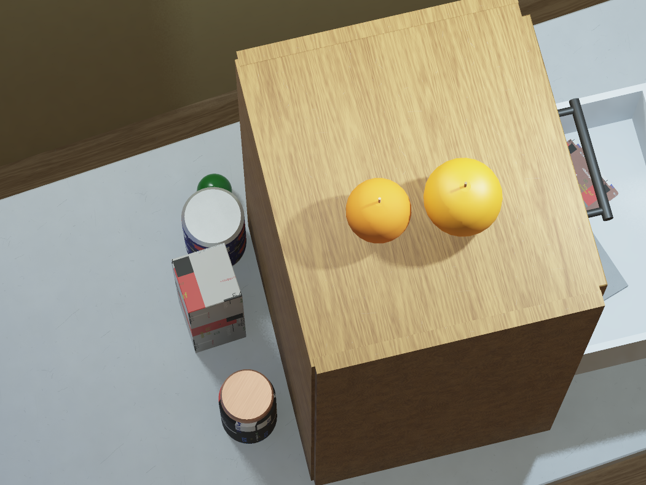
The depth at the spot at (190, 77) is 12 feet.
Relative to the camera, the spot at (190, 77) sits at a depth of 12 feet.
